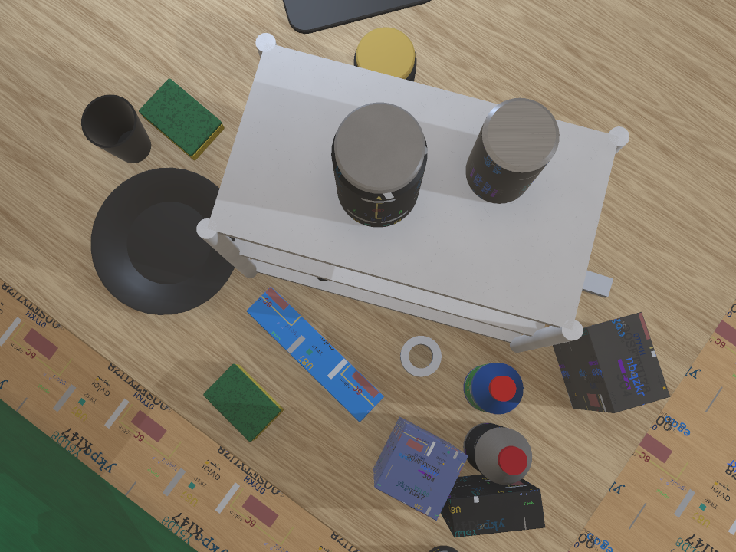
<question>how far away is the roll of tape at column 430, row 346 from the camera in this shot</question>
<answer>101 cm.</answer>
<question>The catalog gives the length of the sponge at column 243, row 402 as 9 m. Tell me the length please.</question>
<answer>About 9 cm, going by the photo. Is 9 m a typo?</answer>
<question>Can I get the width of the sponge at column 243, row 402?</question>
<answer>6 cm.</answer>
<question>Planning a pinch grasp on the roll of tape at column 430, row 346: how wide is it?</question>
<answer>5 cm.</answer>
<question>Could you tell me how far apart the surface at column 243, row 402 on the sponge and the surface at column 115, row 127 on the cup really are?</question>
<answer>41 cm.</answer>
